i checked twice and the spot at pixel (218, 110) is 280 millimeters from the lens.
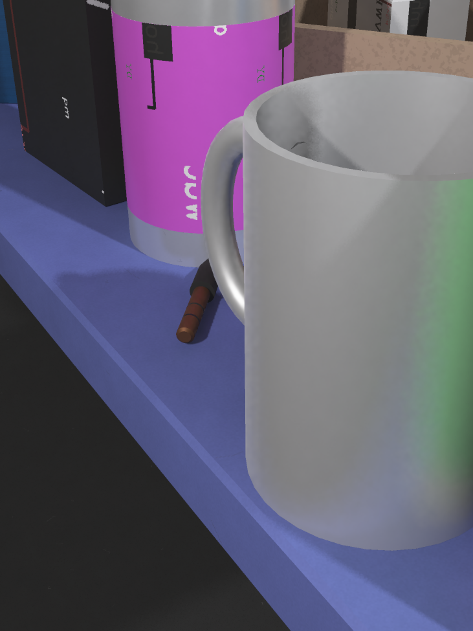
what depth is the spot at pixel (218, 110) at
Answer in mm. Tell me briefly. Based on your figure, 280 millimeters.
